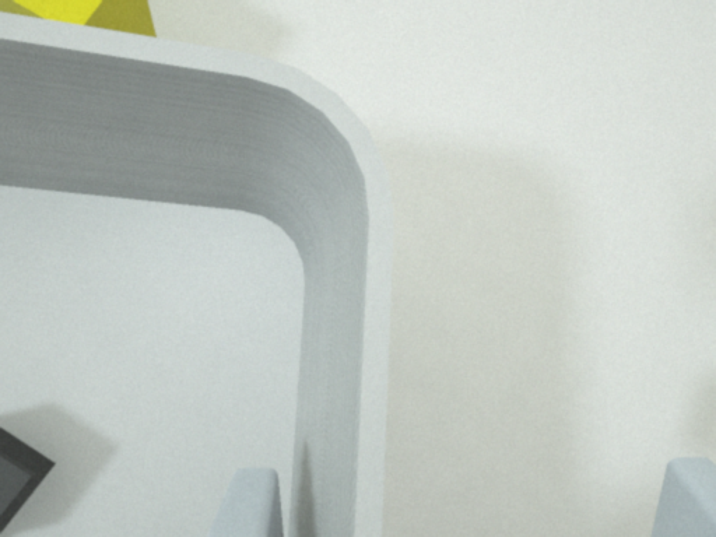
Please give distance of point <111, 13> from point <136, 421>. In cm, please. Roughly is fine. 10 centimeters
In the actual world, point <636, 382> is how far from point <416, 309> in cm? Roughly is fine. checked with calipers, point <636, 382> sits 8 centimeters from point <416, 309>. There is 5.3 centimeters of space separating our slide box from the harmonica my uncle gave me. 8 centimeters
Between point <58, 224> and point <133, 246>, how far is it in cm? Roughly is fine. 2 centimeters
